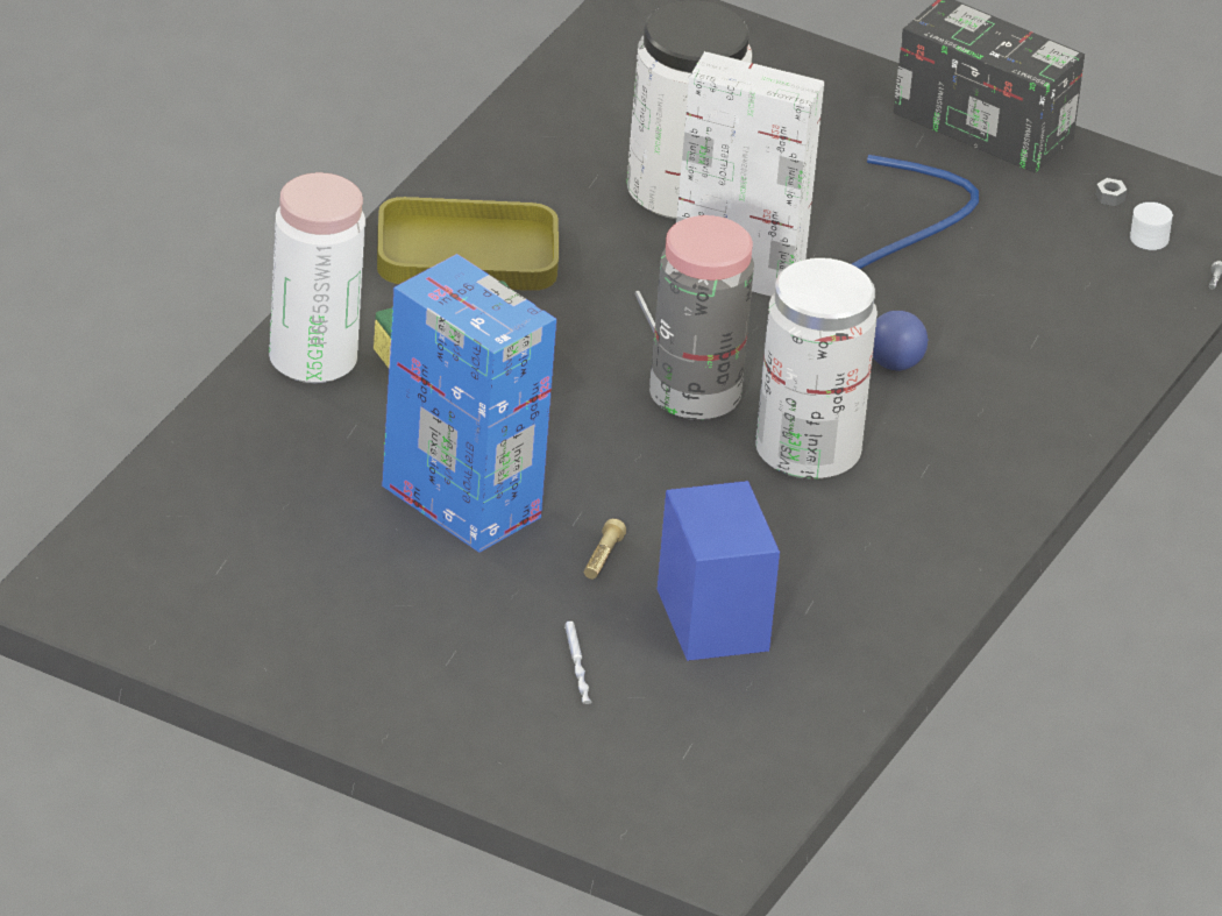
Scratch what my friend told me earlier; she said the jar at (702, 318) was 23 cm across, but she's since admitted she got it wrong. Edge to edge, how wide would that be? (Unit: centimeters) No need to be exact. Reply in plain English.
6 cm
